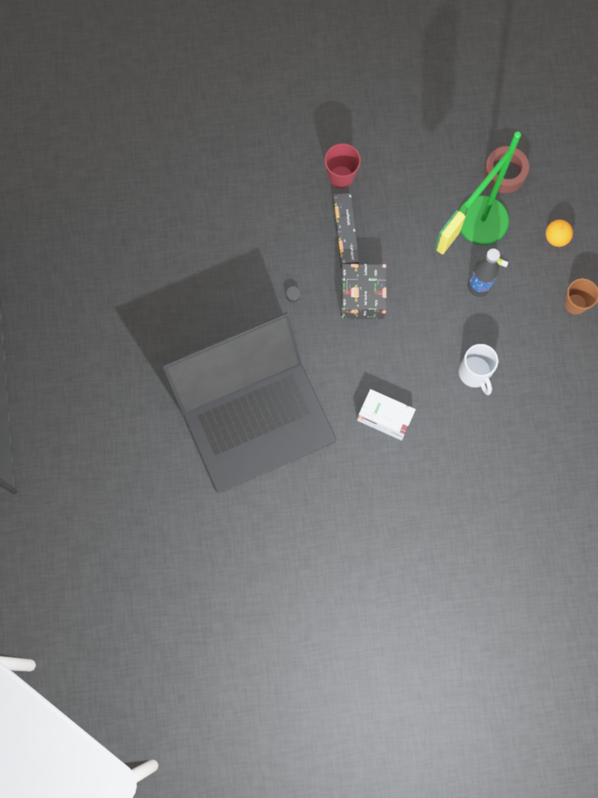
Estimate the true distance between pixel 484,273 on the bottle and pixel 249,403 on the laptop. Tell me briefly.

Straight line: 0.67 m.

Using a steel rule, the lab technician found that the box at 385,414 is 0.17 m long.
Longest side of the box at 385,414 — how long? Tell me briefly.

0.17 m.

